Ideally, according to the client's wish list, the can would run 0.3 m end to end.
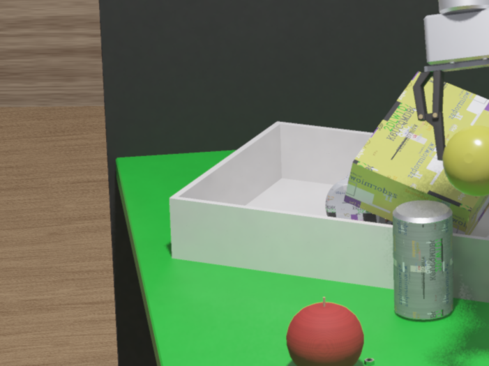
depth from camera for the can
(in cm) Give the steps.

True size ≈ 13.4 cm
Edge pixels: (422, 200), (423, 321)
Apparent size = sqrt((423 - 422)^2 + (321 - 200)^2) = 121 px
Focal length ≈ 2980 px
Depth = focal length * true size / apparent size = 2980 * 13.4 / 121 = 330.0 cm
